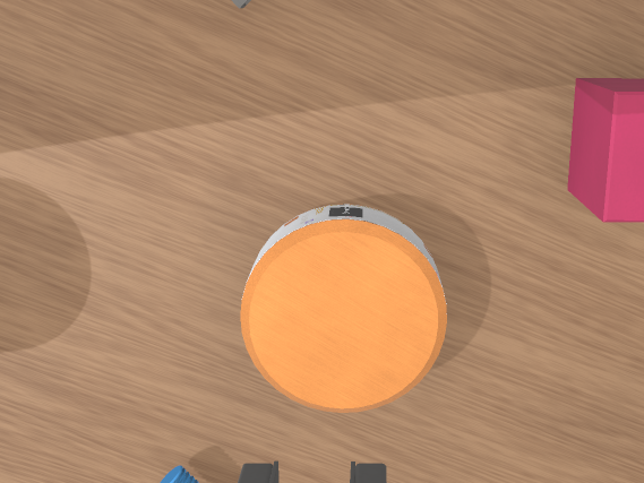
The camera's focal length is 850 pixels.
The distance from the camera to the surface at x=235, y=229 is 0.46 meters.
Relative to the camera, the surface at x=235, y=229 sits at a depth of 0.46 meters.
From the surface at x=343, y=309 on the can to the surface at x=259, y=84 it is 0.123 meters.
